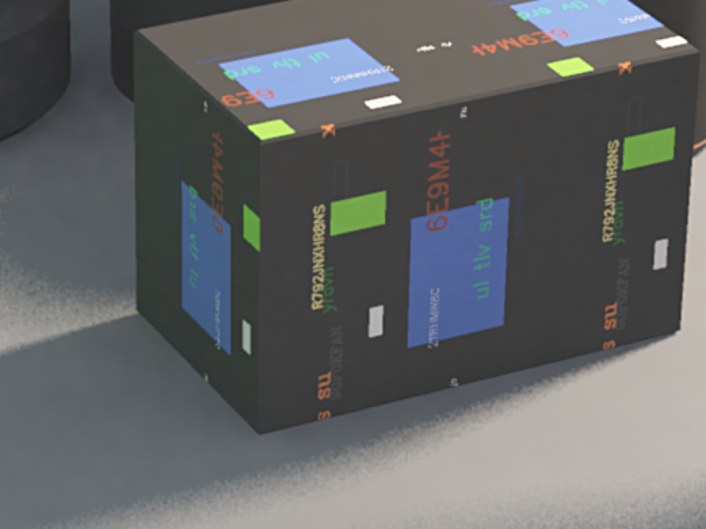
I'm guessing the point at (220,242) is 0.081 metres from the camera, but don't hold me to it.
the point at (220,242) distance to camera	0.831 metres.
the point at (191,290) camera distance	0.851 metres.
